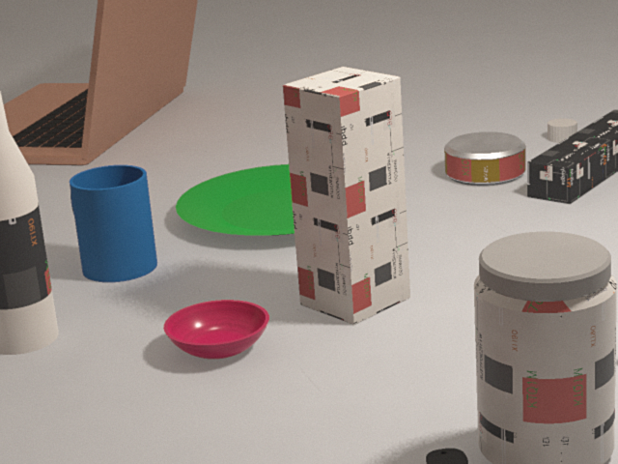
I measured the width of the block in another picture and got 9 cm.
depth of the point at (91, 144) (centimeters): 150
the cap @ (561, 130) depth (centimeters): 146
